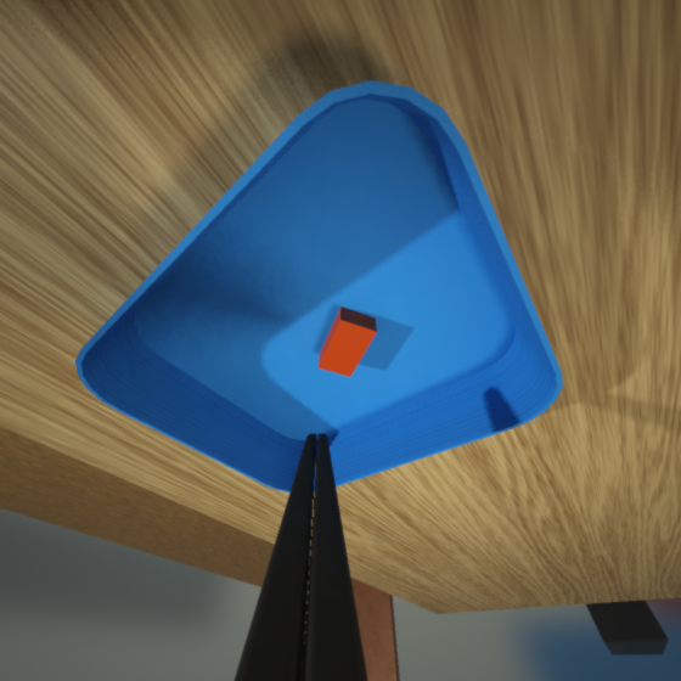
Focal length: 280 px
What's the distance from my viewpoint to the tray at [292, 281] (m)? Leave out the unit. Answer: 0.156
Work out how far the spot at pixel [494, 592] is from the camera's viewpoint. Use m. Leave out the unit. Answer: 0.619
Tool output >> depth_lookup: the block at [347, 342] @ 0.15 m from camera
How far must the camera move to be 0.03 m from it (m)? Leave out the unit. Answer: 0.12
